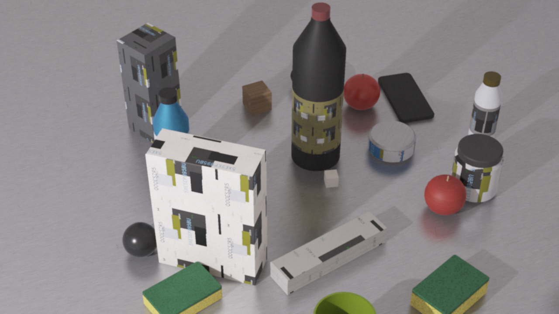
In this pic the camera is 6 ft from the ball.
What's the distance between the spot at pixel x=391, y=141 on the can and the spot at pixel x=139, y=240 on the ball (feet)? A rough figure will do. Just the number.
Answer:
2
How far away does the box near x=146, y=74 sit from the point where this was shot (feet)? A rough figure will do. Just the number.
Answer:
7
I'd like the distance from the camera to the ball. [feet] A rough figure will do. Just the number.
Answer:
6
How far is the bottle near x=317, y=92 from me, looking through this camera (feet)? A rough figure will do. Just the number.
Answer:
6
